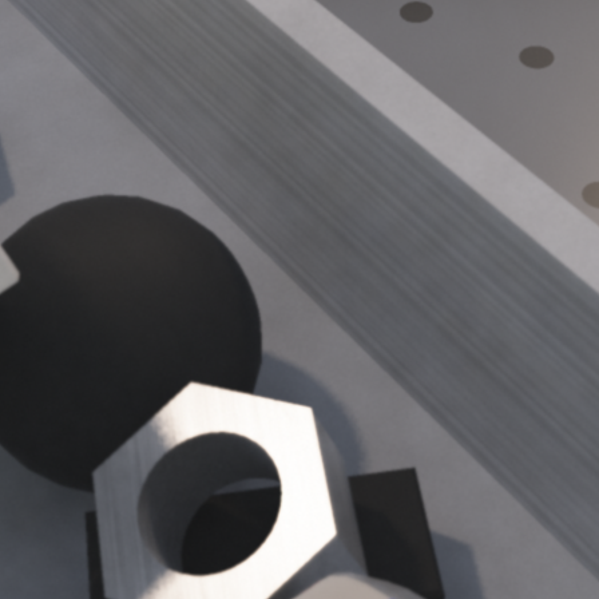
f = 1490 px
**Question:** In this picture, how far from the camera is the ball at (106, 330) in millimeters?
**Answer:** Around 255mm

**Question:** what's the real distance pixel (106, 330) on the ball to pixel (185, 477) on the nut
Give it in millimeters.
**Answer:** Around 29mm

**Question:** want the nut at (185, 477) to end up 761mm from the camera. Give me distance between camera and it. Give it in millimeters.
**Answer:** Around 255mm

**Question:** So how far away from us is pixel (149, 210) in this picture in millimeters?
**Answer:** Around 272mm

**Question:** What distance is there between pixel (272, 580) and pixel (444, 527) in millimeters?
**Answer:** Around 66mm

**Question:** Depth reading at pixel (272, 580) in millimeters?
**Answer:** Around 230mm

